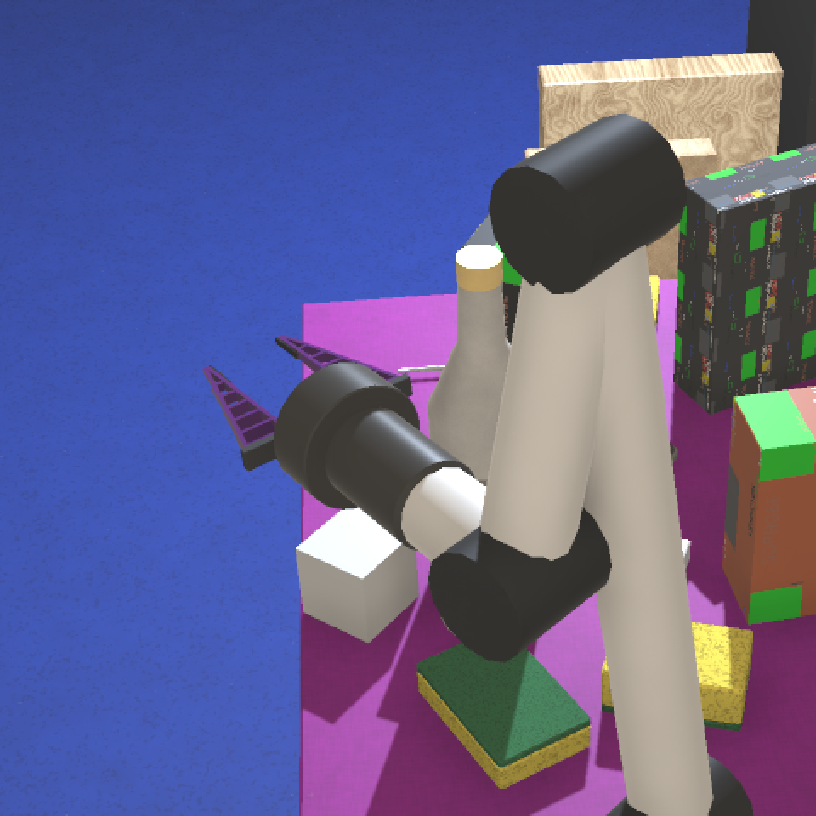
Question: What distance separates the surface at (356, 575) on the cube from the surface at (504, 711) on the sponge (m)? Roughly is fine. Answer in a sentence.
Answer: The 3D distance between the surface at (356, 575) on the cube and the surface at (504, 711) on the sponge comes to 0.15 meters.

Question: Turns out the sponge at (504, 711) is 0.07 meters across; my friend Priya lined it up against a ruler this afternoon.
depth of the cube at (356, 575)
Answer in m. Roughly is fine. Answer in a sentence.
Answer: The depth at the cube at (356, 575) is 1.14 meters.

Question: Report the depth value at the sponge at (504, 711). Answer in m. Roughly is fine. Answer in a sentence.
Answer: The sponge at (504, 711) sits 1.08 meters from the camera.

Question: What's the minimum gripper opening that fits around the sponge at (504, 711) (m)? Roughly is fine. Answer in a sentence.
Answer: In reality, the sponge at (504, 711) is 0.07 meters wide.

